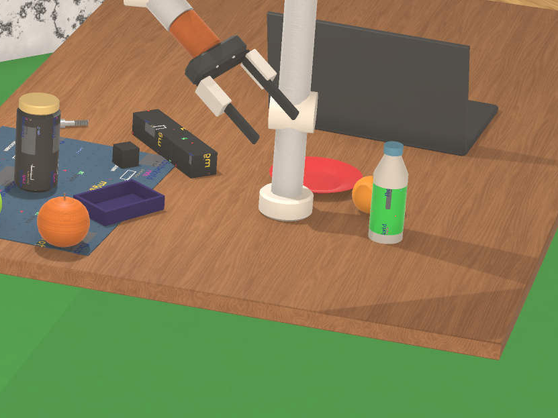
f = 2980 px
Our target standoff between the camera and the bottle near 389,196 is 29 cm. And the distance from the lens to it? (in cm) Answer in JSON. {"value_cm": 461}
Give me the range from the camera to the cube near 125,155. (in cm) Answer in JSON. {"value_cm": 483}
